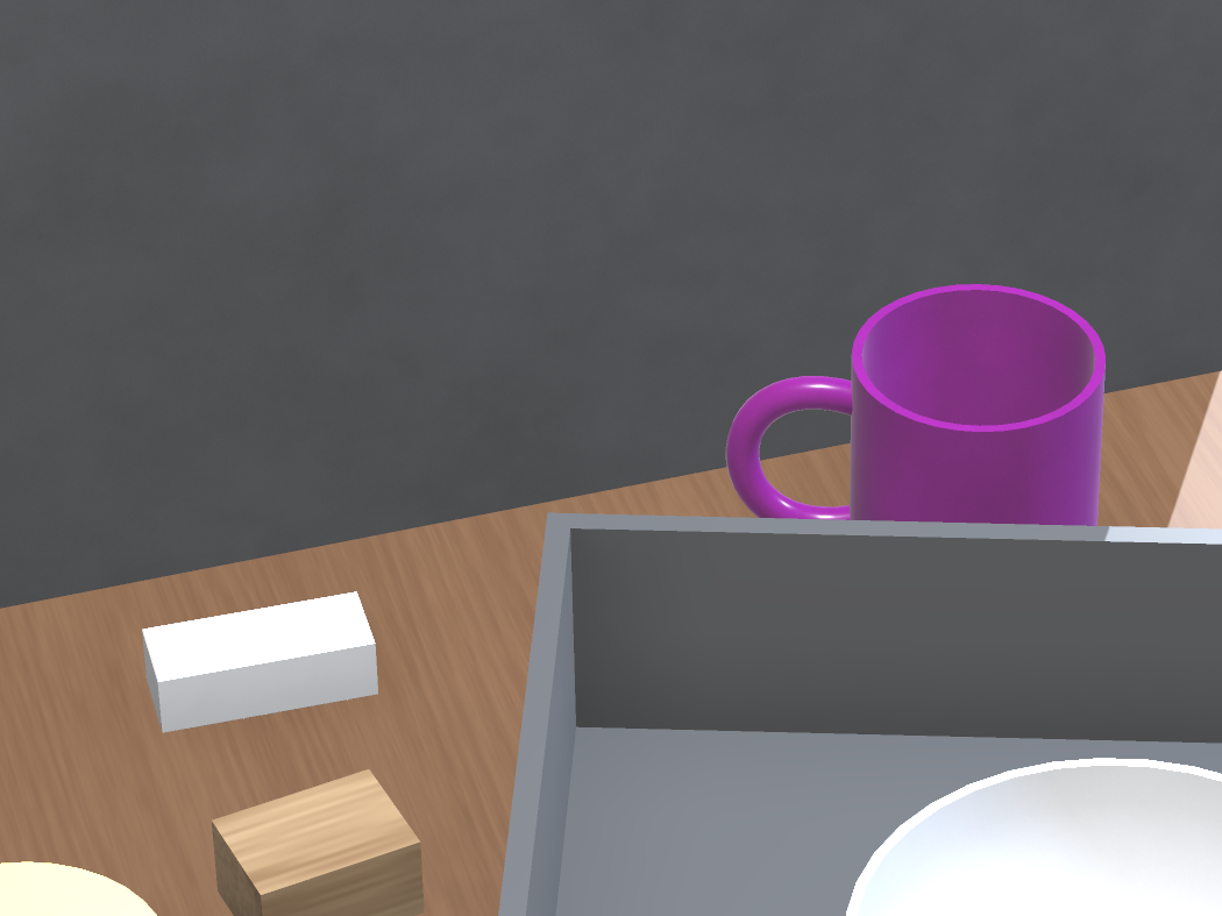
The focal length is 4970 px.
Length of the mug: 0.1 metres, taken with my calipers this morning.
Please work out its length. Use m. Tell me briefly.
It's 0.1 metres, as stated.
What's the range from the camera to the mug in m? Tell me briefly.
It's 1.44 metres away.
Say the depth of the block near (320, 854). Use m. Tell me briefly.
That's 1.3 metres.
